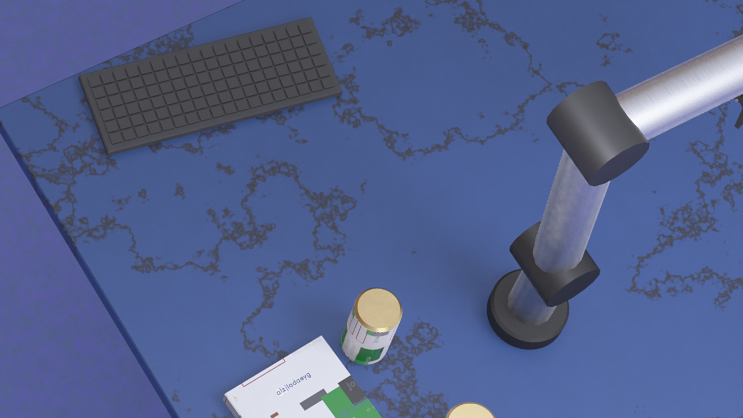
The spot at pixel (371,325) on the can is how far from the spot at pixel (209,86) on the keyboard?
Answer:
Around 0.47 metres, point to point.
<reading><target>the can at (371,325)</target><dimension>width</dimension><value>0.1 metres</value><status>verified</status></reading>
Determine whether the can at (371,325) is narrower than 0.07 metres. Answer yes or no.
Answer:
No
